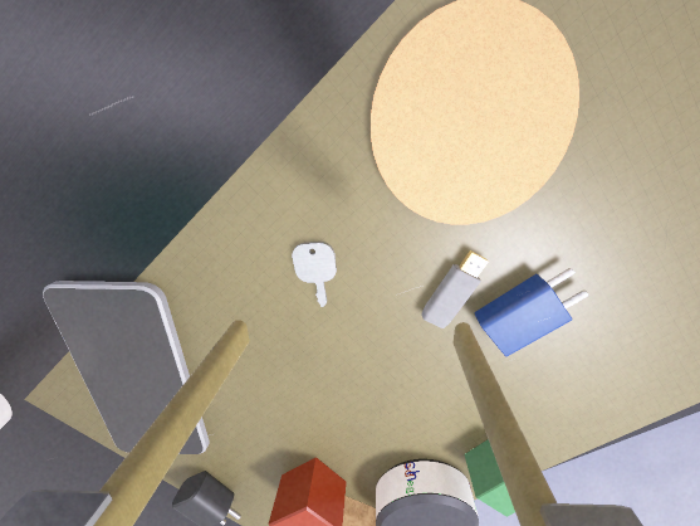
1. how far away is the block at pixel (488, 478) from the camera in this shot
About 22.3 centimeters.
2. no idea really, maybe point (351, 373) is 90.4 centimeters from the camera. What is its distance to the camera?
It's about 22.9 centimeters away.
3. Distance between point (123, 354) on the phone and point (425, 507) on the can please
roughly 25 centimeters
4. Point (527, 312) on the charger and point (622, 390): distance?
Approximately 12.4 centimeters.
